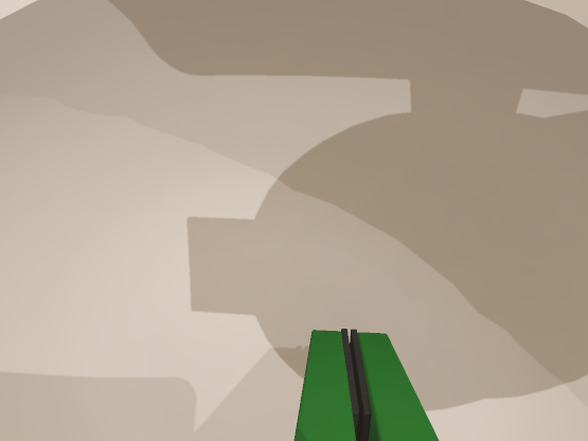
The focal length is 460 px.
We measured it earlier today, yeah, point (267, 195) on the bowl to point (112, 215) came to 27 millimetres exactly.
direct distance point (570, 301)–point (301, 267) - 44 millimetres.
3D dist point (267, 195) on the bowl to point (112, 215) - 27 millimetres.
